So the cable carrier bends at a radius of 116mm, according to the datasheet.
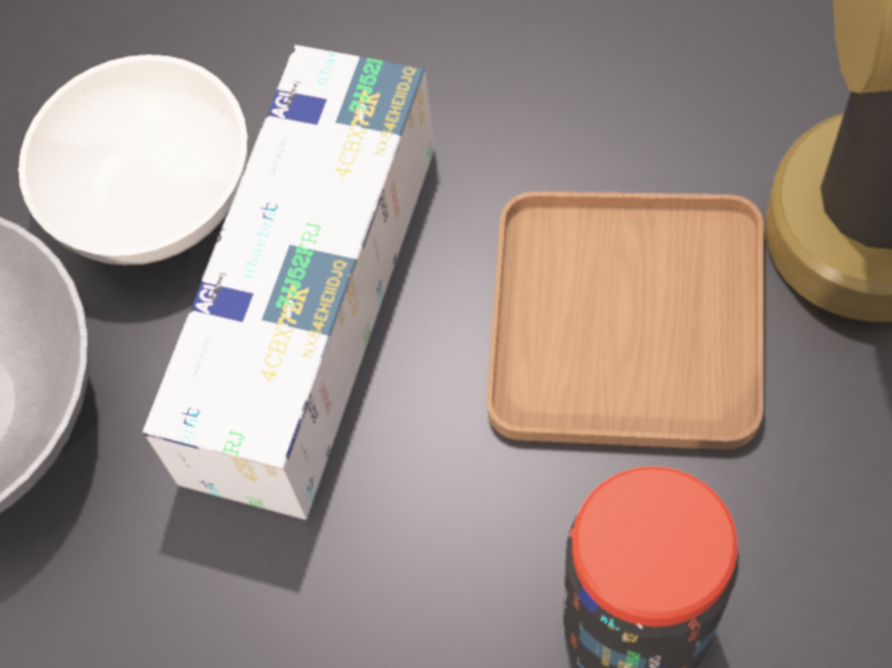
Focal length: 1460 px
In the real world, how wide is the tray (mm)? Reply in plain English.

Roughly 130mm.

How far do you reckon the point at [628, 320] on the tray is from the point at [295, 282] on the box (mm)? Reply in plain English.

It comes to 170mm.

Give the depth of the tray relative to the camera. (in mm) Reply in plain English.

Maybe 724mm.

